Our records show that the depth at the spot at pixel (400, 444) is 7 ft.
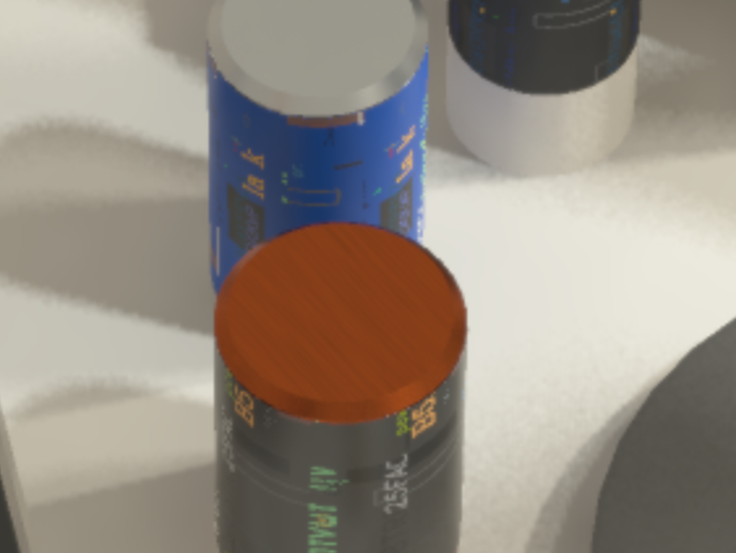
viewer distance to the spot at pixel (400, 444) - 7 ft
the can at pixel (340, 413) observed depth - 7 ft
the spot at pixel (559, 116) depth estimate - 8 ft
